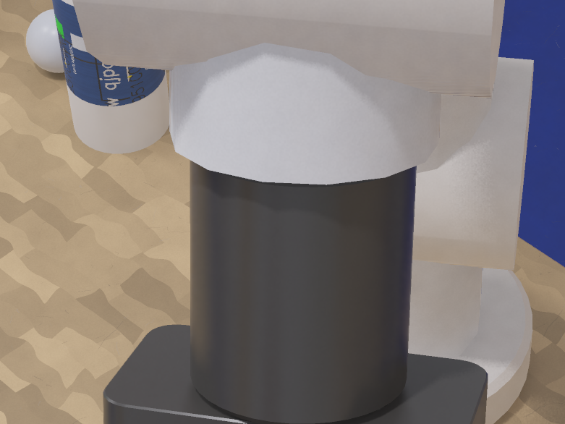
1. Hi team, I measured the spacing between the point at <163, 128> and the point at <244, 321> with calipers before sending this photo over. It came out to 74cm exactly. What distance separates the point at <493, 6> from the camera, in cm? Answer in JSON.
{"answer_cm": 56.8}
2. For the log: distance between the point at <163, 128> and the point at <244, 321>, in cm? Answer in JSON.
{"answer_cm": 74}
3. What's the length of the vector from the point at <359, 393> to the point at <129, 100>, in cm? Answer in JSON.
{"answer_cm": 70.3}
